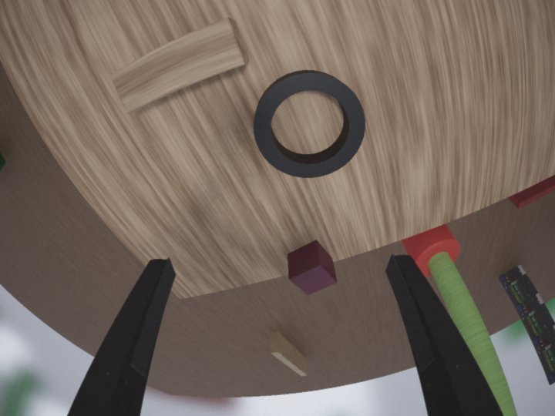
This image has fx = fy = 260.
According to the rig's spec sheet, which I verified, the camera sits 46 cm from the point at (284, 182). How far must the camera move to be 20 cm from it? 26 cm.
